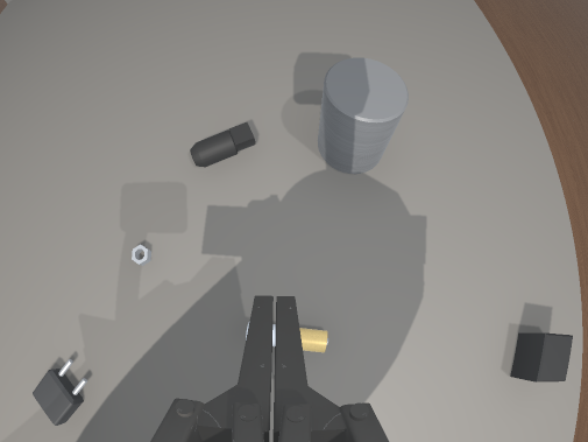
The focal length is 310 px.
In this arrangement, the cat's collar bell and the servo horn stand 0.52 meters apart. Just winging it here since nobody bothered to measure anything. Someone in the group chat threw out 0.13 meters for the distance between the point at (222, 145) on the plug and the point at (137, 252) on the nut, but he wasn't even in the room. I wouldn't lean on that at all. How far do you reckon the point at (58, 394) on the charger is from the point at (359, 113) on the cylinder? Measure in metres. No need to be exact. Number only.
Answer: 0.28
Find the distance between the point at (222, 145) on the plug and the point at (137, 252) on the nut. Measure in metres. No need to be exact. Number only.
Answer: 0.1
